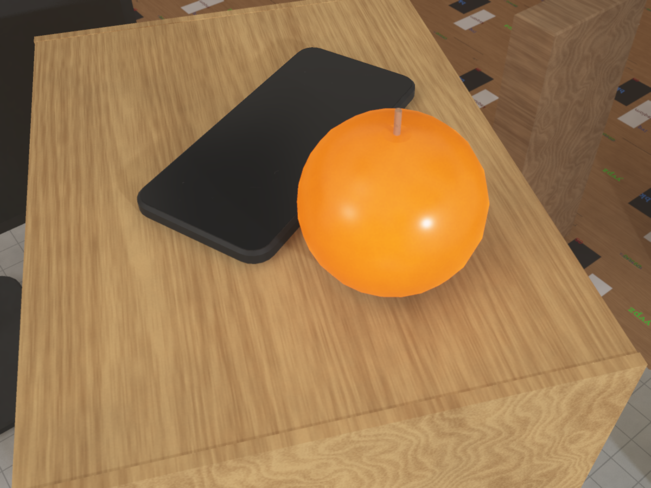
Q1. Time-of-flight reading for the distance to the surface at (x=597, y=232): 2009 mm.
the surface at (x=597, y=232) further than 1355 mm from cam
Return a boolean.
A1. True

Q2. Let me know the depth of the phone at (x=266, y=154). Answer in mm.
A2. The camera is 347 mm from the phone at (x=266, y=154).

